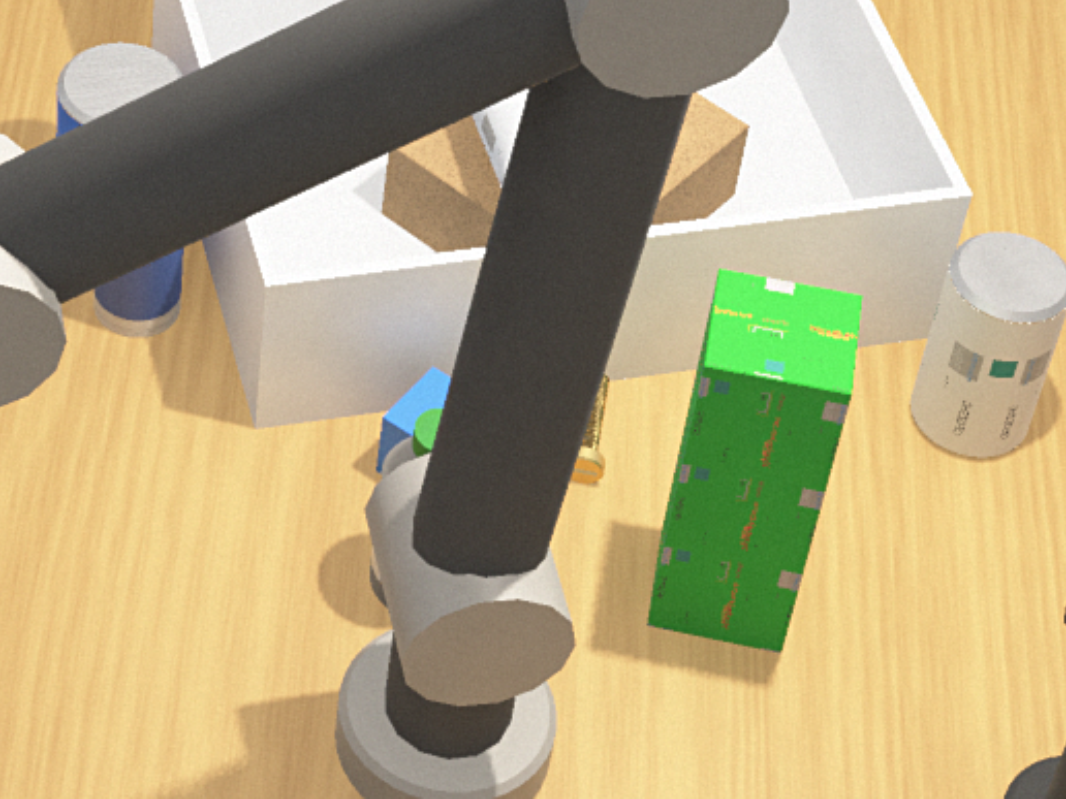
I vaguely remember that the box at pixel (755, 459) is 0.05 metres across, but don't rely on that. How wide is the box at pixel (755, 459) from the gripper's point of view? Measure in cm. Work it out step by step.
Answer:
Depth ≈ 161.3 cm
Opposite edges: (680, 444), (829, 477)
Size in pixels = √((829 − 680)² + (477 − 444)²) = 153 px
Focal length ≈ 3240 px
True size = depth × size in pixels ÷ focal length = 161.3 × 153 ÷ 3240 = 7.6 cm
